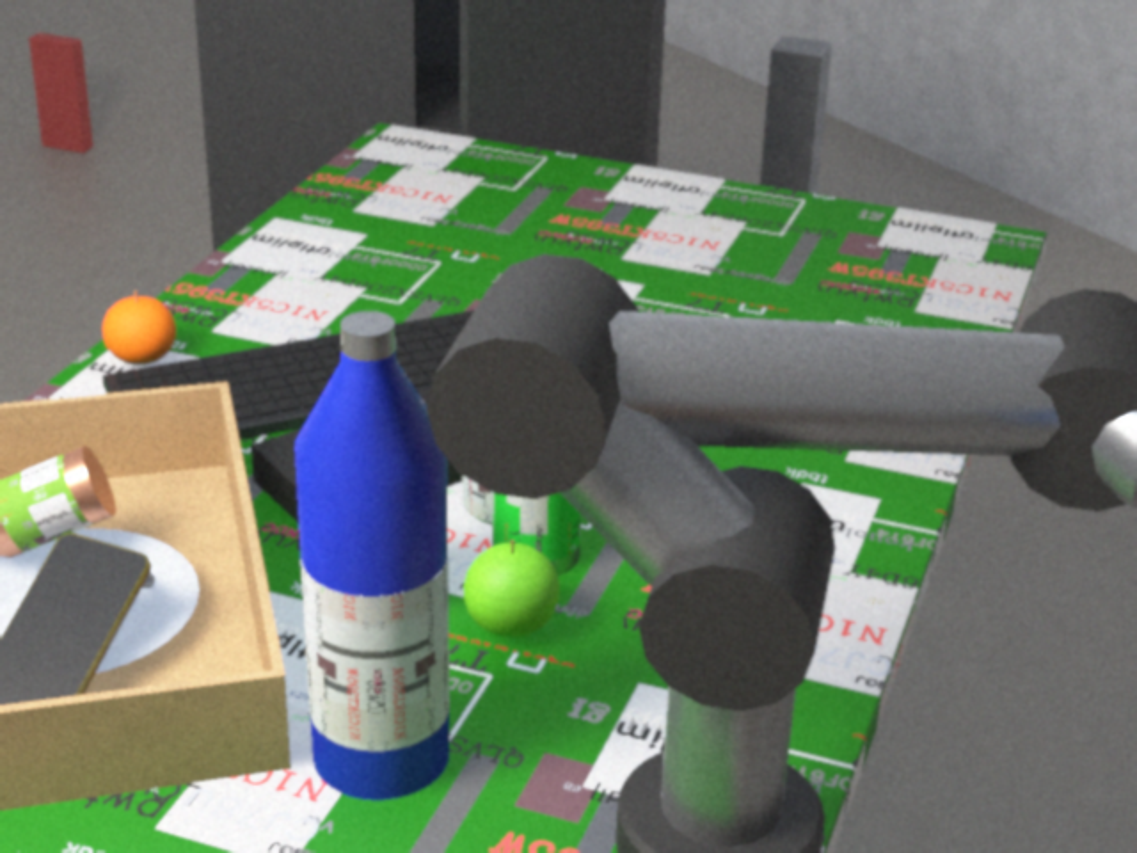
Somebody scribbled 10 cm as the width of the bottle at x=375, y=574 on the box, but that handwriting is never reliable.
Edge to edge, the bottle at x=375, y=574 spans 8 cm.
